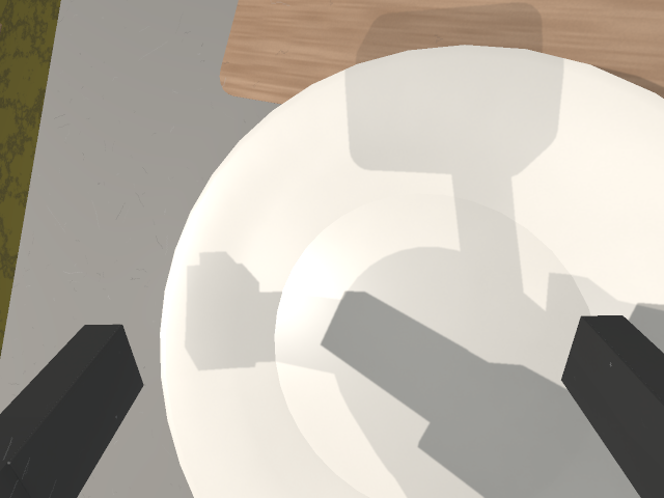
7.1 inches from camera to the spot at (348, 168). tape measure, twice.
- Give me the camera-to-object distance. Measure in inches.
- 7.1 inches
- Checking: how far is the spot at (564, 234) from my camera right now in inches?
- 5.9 inches
